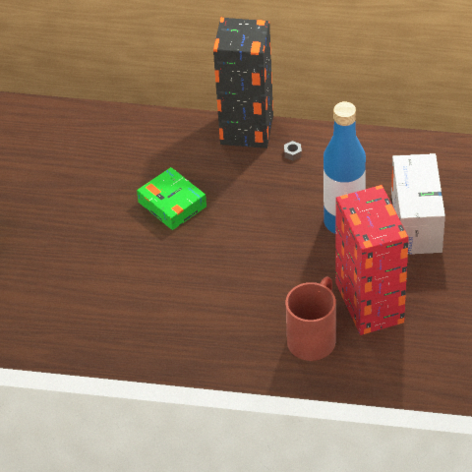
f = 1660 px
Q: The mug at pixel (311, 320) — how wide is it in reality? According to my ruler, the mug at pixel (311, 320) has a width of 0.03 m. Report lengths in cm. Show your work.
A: True size = 3.0 cm (your figure)
No estimate is needed, so the answer is 3.0 cm.
